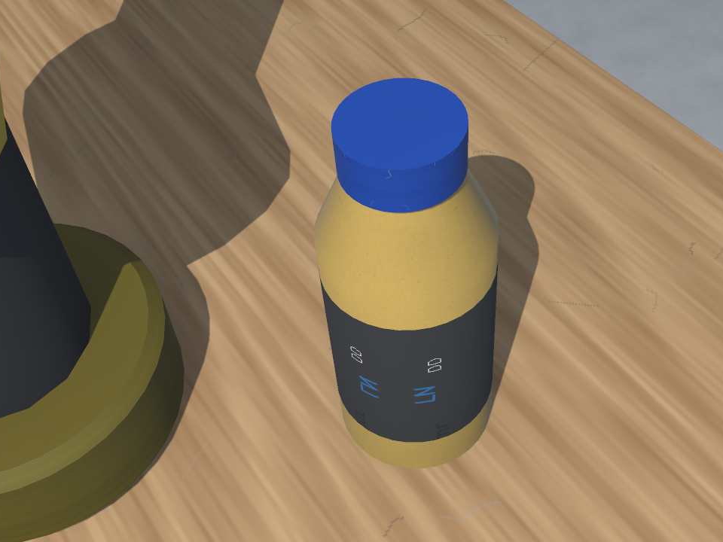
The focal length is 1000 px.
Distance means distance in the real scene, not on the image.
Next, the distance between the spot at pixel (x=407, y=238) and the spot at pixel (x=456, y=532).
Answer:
About 3.8 inches
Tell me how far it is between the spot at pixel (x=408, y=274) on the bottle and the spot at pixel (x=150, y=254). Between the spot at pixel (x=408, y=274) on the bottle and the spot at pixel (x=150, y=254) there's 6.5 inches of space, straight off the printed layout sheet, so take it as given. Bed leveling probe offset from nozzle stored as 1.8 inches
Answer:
6.5 inches
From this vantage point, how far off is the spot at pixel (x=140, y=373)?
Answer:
About 11.9 inches
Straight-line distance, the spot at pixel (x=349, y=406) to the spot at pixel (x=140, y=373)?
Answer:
About 2.5 inches
